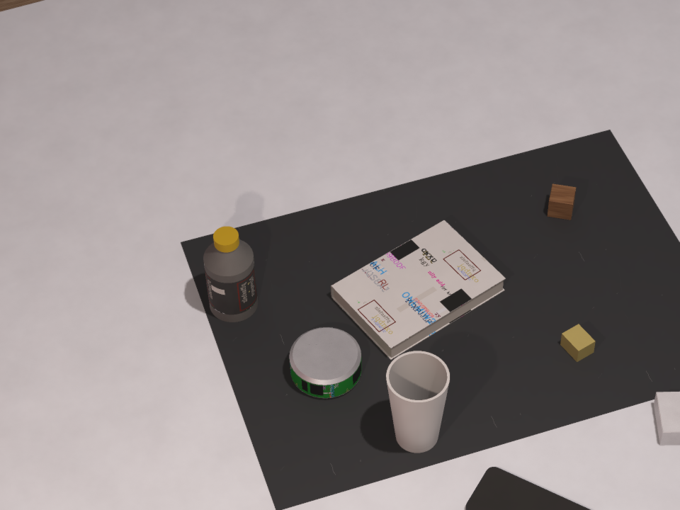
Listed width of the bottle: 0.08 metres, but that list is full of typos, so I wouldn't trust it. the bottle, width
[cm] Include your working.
Distance from the camera ≈ 197.7 cm
Endpoints: (205, 277), (254, 271)
Apparent size = √((254 − 205)² + (277 − 271)²) = 49 px
Focal length ≈ 1650 px
Actual size = distance from the camera × apparent size / focal length = 197.7 × 49 / 1650 = 5.9 cm
